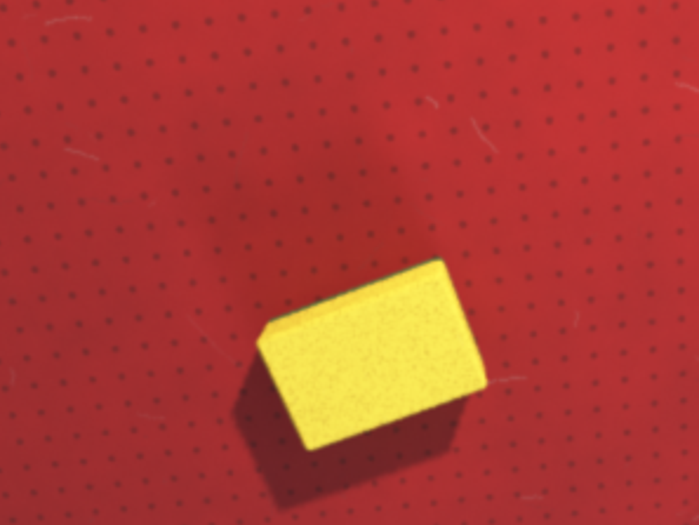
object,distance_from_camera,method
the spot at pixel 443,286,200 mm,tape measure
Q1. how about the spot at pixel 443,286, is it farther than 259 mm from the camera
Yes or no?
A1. no

